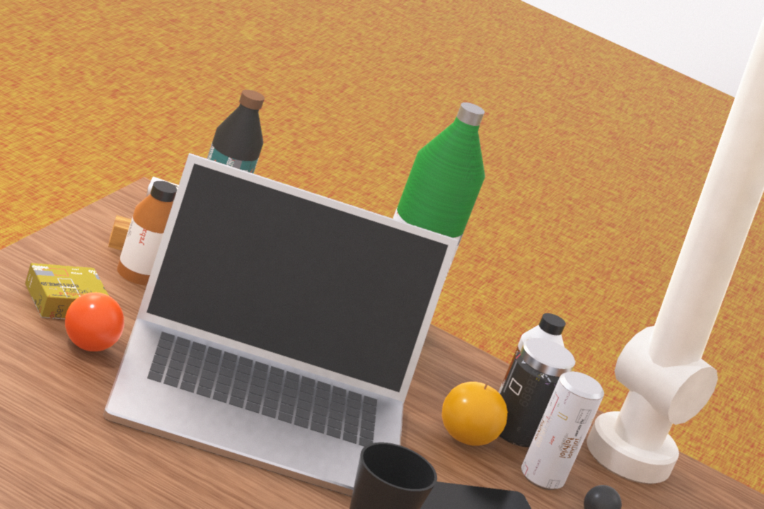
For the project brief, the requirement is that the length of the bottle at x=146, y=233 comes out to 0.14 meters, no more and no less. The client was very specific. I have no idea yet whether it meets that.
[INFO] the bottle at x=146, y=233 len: 0.13 meters
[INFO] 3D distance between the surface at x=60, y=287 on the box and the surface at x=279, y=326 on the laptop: 0.26 meters
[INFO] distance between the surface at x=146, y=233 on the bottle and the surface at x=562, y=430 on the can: 0.55 meters
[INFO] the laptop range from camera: 2.27 meters
